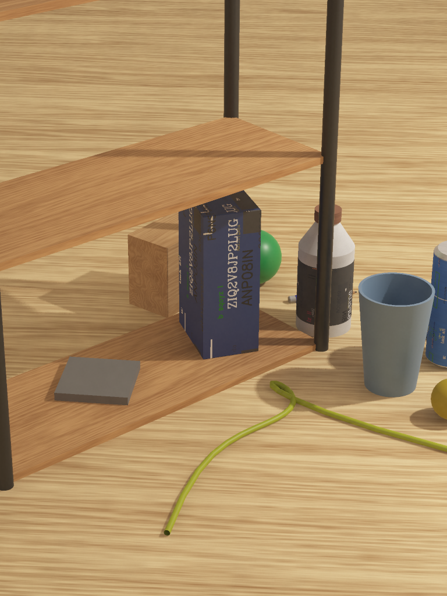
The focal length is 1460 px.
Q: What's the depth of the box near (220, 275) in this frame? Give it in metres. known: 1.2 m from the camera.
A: It's 1.2 m, as stated.
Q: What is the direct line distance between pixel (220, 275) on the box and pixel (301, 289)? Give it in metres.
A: I get 0.1 m.
